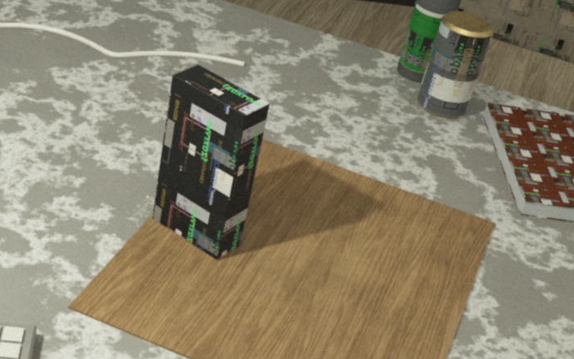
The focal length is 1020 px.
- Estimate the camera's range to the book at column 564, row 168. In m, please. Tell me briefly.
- 1.219 meters from the camera.
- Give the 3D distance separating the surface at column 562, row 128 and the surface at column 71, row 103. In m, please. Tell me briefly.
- Approximately 0.614 meters.
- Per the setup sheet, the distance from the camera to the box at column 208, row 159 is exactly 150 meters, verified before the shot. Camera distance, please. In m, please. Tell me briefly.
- That 150 meters doesn't fit this picture. I'd estimate 0.932 meters.
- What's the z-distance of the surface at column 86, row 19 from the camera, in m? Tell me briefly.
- The surface at column 86, row 19 sits about 1.35 meters away.
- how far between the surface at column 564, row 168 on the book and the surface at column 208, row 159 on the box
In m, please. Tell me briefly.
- My estimate is 0.493 meters.
